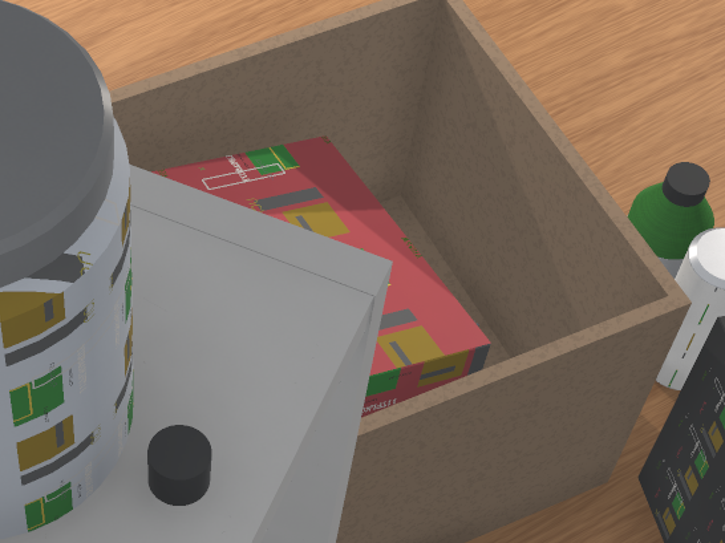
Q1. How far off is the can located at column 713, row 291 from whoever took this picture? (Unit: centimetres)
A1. 114.1 cm

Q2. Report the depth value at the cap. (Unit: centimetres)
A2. 44.6 cm

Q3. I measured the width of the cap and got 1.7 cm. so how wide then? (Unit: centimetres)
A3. 1.7 cm

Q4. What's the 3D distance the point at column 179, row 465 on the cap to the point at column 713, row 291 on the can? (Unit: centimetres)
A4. 81.5 cm

